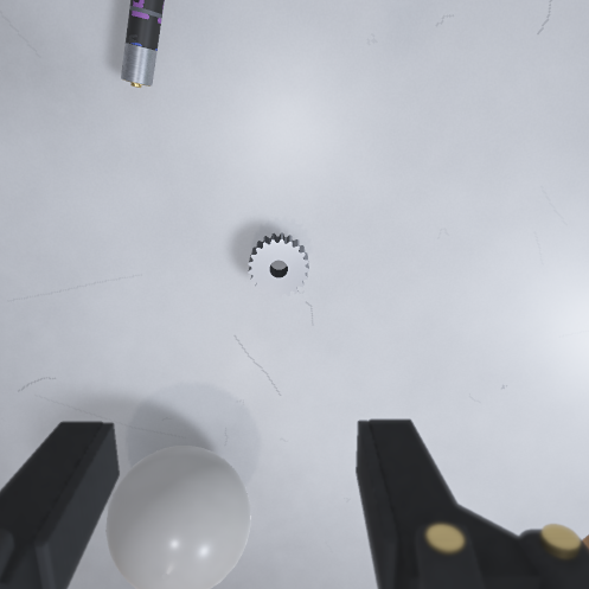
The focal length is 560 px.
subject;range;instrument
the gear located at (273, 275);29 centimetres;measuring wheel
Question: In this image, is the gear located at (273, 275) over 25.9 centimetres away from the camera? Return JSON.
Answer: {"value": true}

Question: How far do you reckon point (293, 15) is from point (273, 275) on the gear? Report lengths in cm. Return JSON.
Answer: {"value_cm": 12.5}

